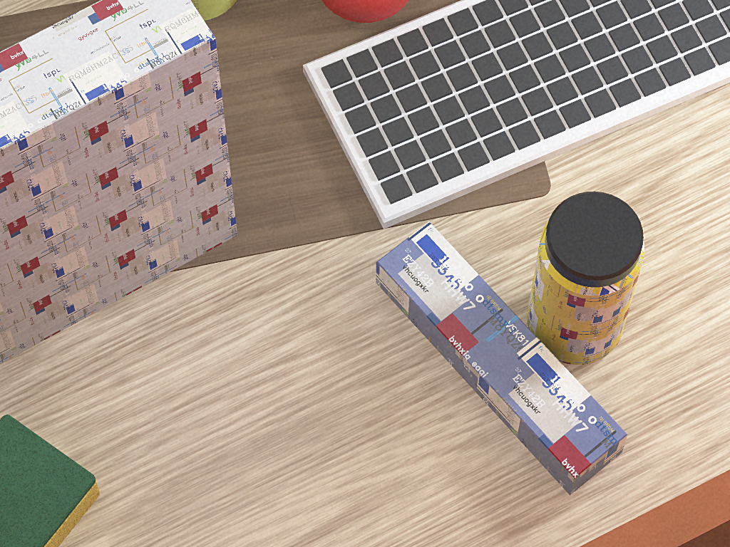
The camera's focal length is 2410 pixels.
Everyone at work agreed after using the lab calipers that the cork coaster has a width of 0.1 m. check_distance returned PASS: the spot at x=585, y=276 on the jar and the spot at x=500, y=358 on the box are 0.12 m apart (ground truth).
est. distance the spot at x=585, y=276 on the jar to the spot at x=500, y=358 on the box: 0.12 m.
